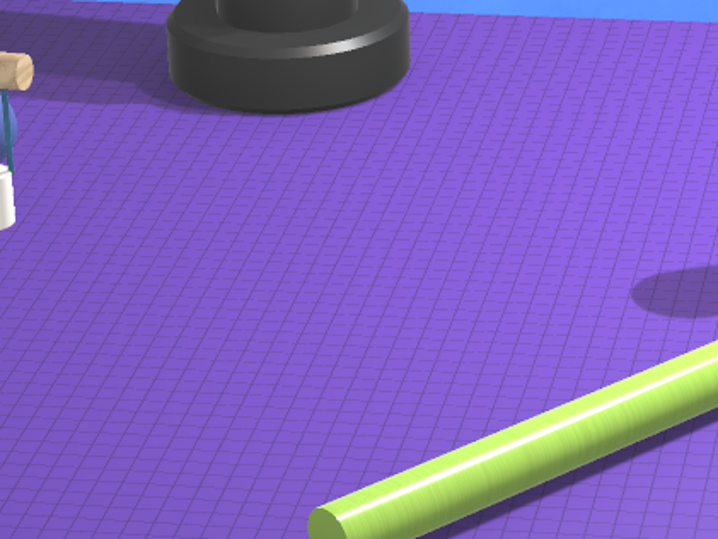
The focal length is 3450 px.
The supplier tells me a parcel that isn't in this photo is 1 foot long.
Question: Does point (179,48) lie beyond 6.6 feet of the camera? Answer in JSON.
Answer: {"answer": false}

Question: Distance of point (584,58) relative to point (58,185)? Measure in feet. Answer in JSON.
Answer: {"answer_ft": 1}

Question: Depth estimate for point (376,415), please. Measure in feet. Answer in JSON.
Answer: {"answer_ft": 4.6}

